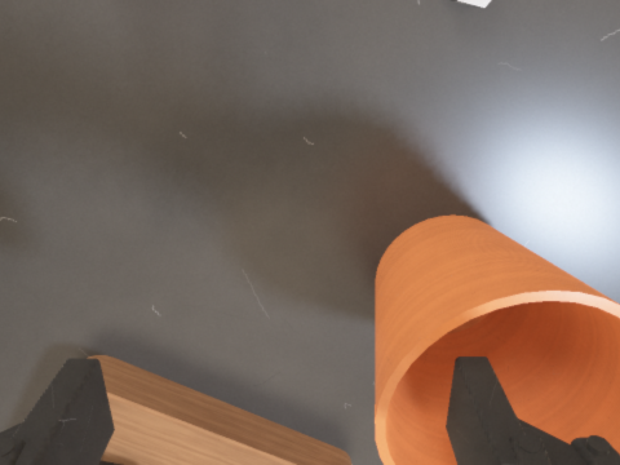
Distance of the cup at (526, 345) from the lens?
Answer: 192 millimeters
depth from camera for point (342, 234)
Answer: 200 millimeters
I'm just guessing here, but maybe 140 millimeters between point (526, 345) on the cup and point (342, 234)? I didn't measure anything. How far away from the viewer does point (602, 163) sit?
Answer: 191 millimeters
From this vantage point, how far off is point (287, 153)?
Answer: 185 millimeters
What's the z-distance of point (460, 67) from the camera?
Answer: 174 millimeters
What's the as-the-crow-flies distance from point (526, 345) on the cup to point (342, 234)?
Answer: 83 millimeters
